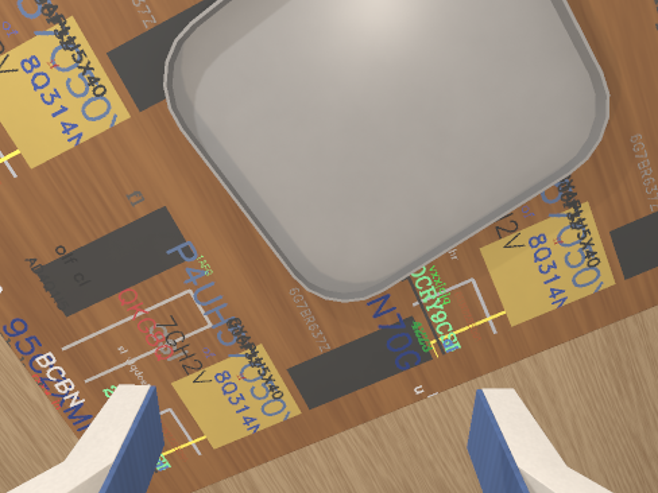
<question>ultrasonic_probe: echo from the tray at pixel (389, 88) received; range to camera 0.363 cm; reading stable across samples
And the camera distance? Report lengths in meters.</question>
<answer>About 0.363 m, going by the photo. Is 0.363 cm a typo?</answer>
